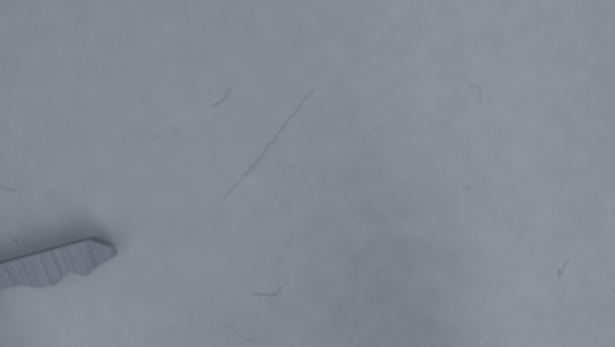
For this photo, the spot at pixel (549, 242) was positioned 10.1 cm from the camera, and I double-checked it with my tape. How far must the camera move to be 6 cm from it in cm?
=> 4.1 cm.
